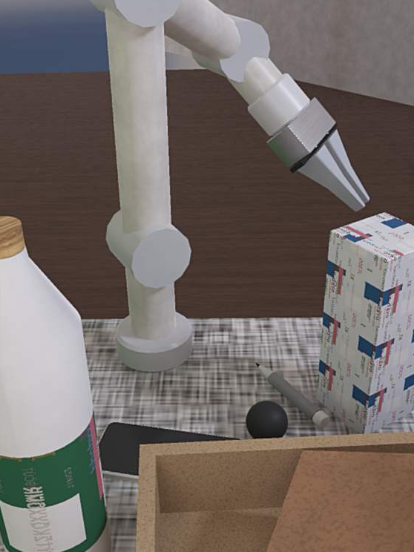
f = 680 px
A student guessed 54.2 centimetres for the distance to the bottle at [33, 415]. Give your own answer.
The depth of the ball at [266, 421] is 67 centimetres.
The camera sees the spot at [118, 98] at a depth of 66.2 centimetres.
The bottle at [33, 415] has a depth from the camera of 45.2 centimetres.
